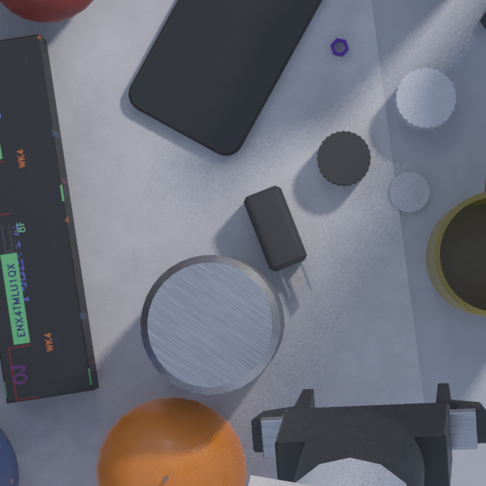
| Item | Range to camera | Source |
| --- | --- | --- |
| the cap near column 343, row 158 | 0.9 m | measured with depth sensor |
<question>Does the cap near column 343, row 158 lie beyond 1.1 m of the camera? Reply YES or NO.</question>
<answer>NO</answer>
